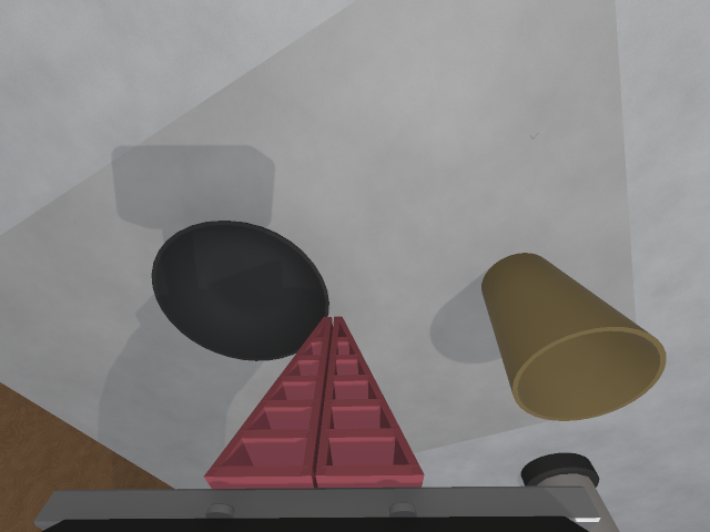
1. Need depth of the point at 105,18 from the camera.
18.1 centimetres
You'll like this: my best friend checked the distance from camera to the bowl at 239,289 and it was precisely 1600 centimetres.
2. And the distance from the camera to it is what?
Roughly 27.6 centimetres. The 1600 centimetres figure must have the wrong number or unit.
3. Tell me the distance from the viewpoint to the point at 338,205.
23.7 centimetres
